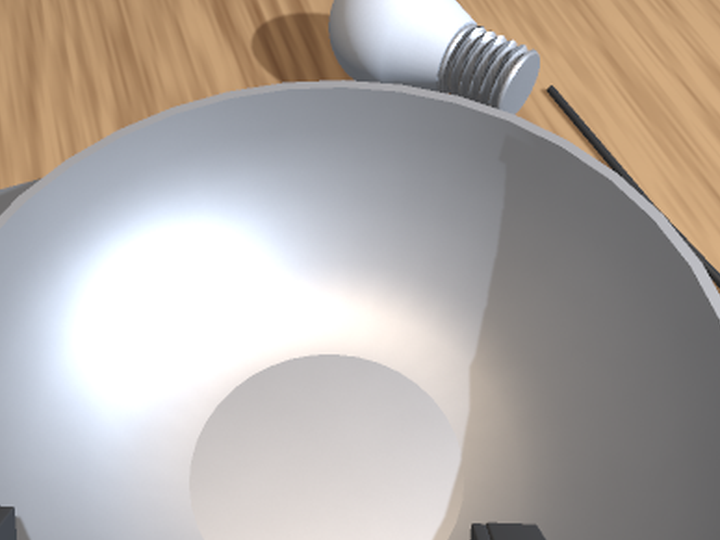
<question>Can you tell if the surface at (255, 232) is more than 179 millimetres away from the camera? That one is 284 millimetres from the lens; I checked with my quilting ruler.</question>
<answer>yes</answer>
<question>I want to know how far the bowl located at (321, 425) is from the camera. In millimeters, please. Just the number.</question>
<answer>263</answer>
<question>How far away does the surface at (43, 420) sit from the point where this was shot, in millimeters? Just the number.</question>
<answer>240</answer>
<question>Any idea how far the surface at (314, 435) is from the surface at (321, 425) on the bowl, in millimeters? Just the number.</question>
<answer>4</answer>
